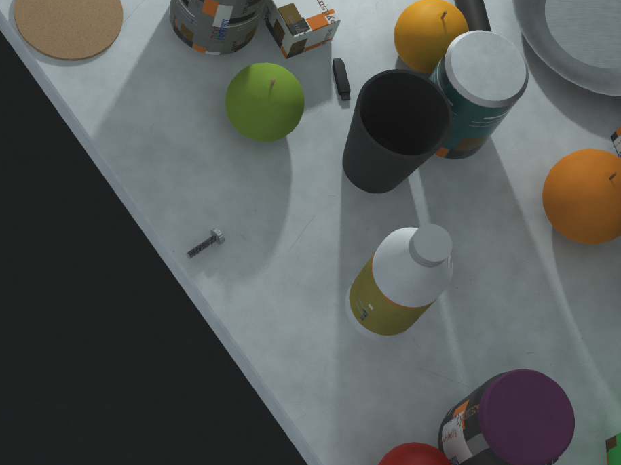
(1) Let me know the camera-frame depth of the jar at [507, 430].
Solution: 90.9 cm.
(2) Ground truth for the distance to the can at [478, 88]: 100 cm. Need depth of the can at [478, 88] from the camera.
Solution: 100 cm.
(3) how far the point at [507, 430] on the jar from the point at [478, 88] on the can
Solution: 28.2 cm.
